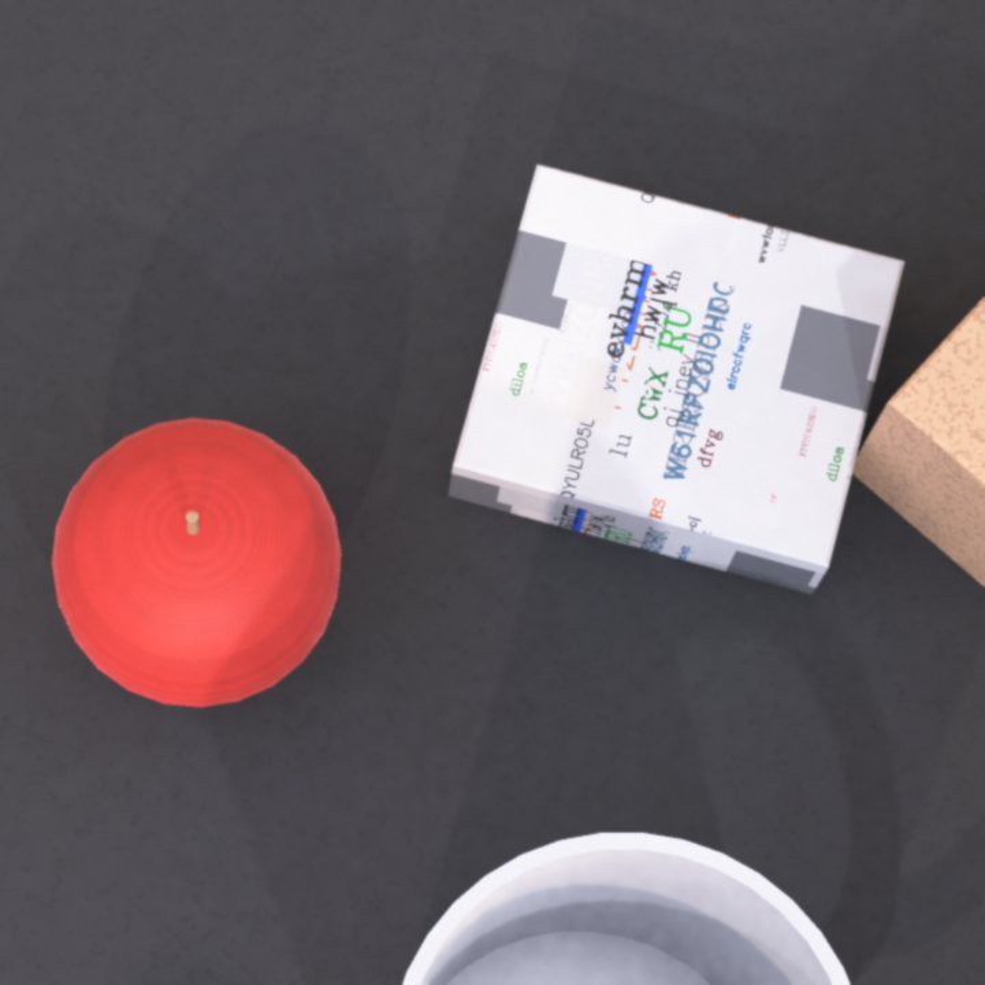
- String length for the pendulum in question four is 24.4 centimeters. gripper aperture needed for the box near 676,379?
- 8.3 centimeters
